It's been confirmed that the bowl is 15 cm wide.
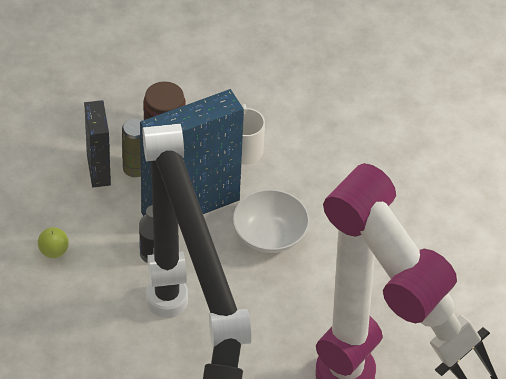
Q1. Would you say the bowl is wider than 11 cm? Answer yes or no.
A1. yes

